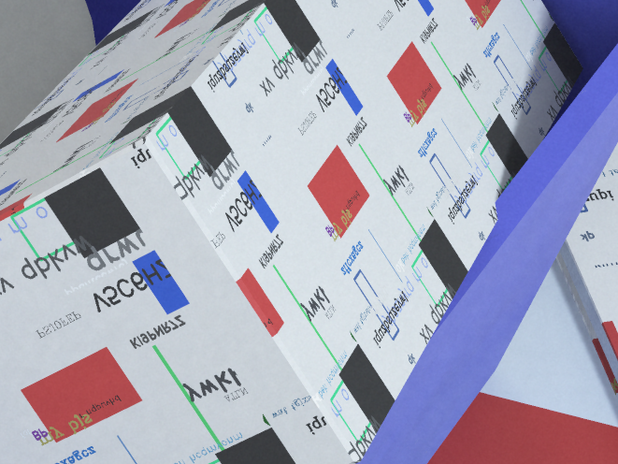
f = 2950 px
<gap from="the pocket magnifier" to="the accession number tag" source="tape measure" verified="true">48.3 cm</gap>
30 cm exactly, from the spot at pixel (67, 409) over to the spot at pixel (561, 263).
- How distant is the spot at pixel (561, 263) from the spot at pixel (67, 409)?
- I get 30 cm.
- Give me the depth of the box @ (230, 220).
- The depth is 49.1 cm.
